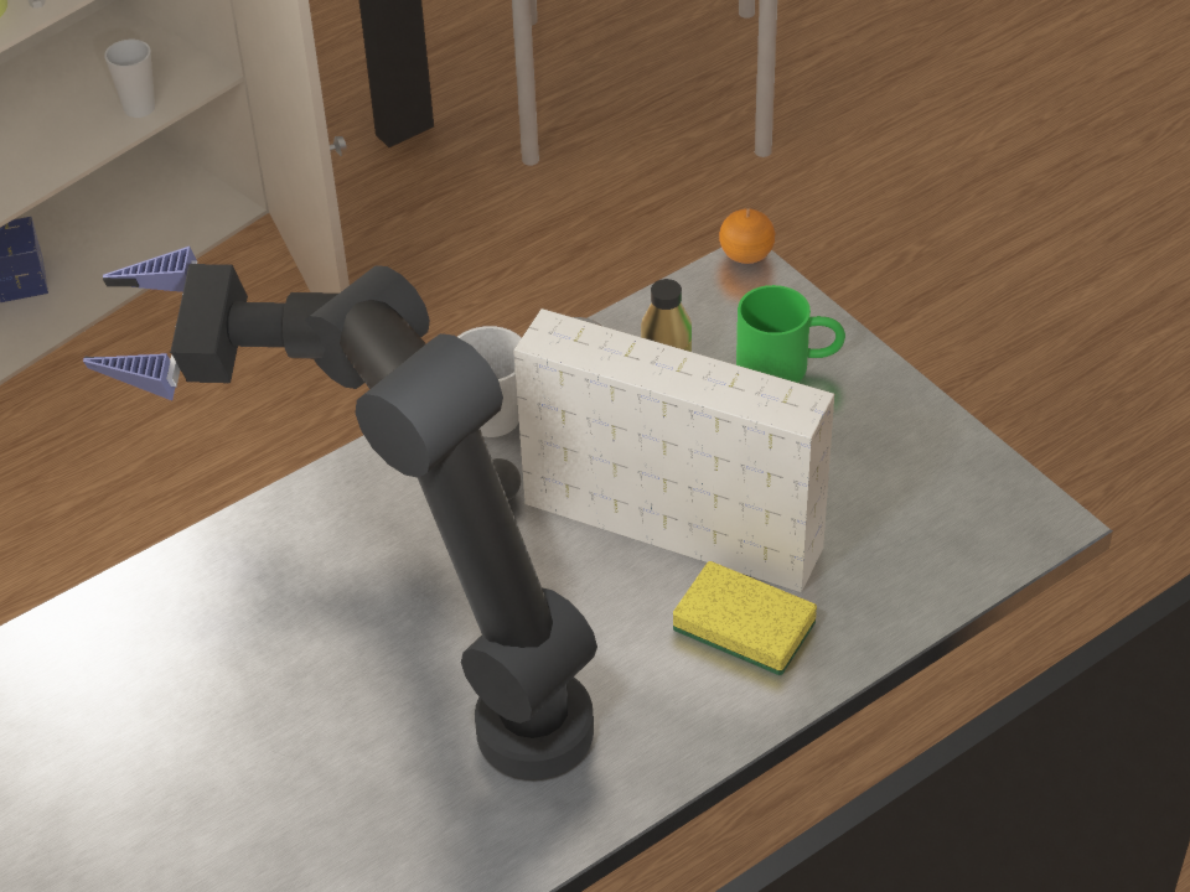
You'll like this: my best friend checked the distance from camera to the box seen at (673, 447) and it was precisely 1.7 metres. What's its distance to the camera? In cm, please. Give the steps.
Distance = 170.0 cm (as stated)
Answer: 170.0 cm
